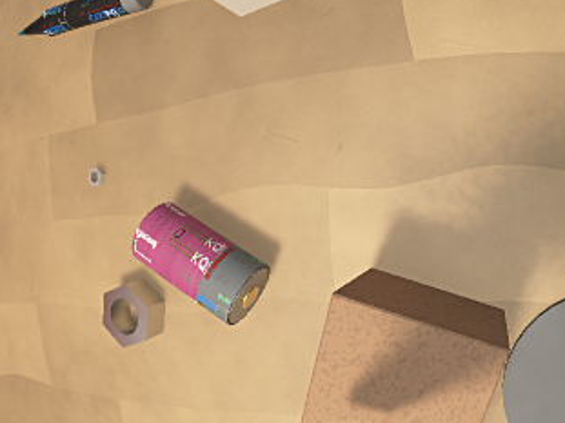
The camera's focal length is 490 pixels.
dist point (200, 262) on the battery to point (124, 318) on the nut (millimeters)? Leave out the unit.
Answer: 85
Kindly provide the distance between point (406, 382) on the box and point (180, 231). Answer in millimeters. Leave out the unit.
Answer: 123
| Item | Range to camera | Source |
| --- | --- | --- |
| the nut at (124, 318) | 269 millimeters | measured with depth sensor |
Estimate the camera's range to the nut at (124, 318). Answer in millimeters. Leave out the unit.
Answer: 269
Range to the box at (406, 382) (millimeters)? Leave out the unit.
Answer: 154
